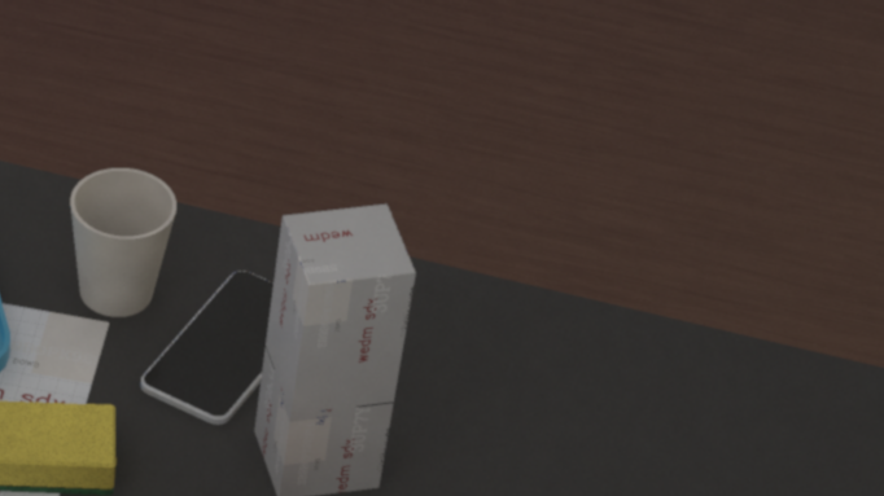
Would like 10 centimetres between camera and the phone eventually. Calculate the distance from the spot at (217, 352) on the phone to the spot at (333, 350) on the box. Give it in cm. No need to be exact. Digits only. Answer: 21
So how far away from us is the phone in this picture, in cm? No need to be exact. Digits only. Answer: 257
